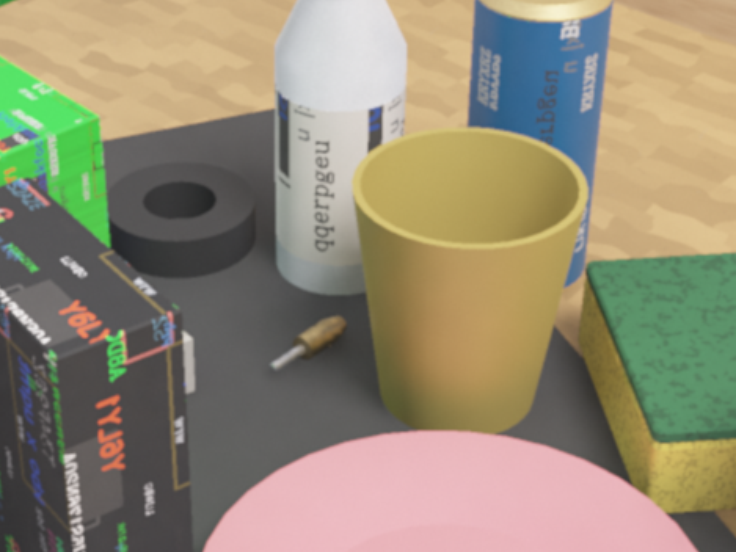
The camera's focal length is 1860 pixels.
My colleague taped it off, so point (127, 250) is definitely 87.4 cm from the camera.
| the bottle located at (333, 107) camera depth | 81 cm |
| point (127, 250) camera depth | 87.4 cm |
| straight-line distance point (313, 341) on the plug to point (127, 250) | 11.4 cm |
